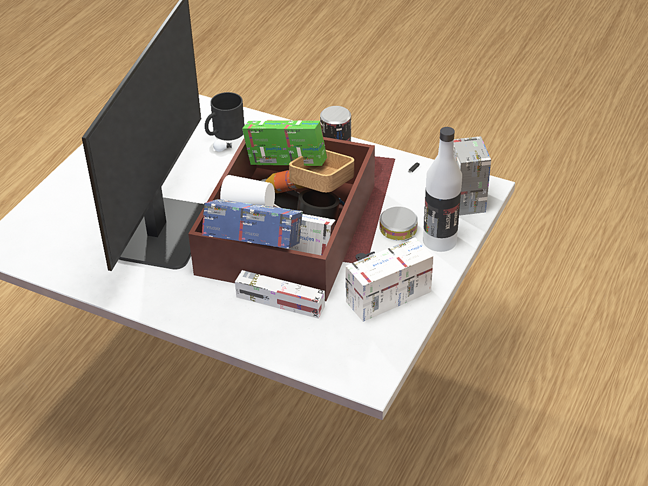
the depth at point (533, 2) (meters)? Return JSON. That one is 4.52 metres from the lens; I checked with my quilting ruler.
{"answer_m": 4.52}

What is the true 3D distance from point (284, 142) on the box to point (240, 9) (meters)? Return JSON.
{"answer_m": 2.11}

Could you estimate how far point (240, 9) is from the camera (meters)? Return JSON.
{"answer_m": 4.52}

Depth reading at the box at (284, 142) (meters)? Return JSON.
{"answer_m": 2.54}

